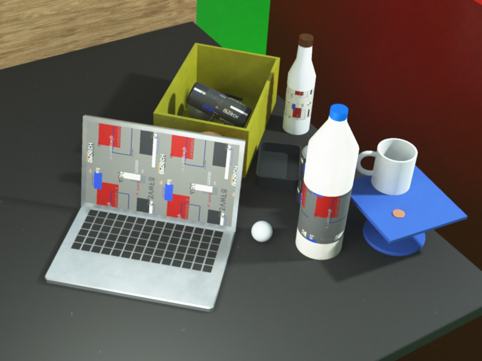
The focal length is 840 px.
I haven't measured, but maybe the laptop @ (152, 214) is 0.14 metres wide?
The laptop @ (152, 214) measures 0.31 metres across.
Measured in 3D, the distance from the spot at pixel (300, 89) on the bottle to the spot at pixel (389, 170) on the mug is 0.34 metres.
